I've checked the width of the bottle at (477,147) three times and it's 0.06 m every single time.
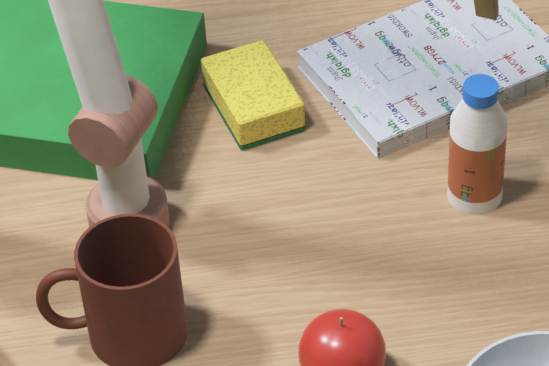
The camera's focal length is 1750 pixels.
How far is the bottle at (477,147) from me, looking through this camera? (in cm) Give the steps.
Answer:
Physical size ≈ 6.0 cm (as stated)
Opposite edges: (449, 143), (505, 145)
Size in pixels = √((505 − 449)² + (145 − 143)²) = 56 px
Depth = focal length × physical size ÷ size in pixels = 1750 × 6.0 ÷ 56 = 187.5 cm
